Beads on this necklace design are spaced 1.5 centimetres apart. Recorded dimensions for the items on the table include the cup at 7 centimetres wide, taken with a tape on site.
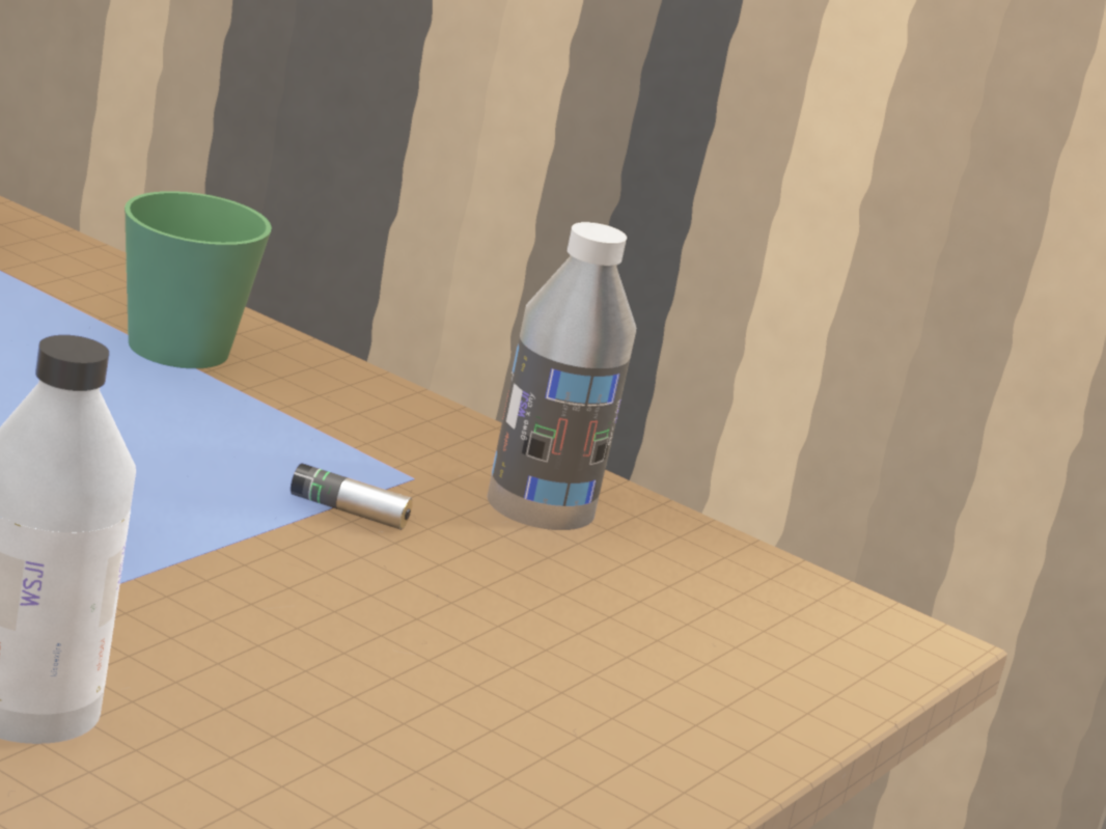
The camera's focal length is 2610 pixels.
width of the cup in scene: 7 centimetres
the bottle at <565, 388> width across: 6 centimetres
